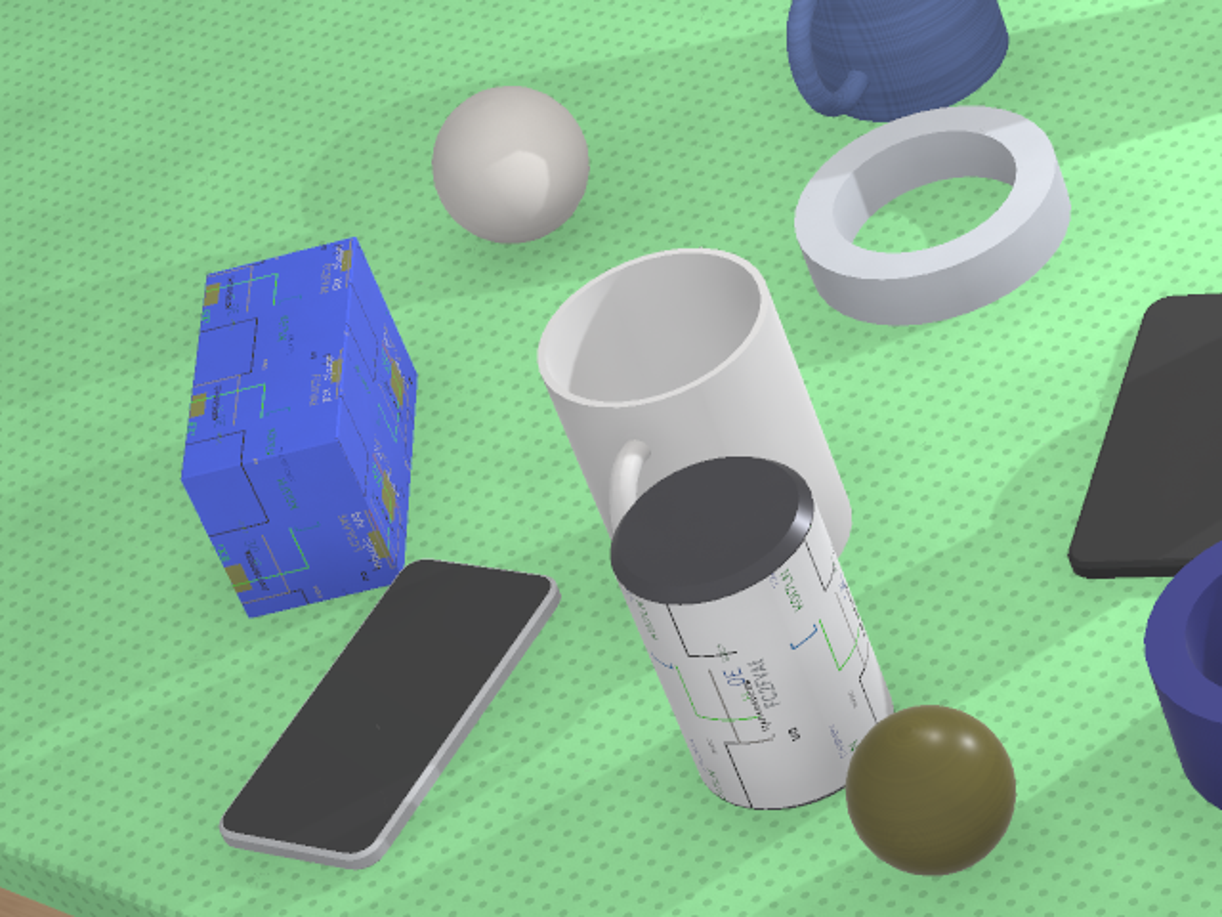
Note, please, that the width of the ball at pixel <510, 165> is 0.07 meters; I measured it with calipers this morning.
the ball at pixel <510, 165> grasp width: 0.07 meters
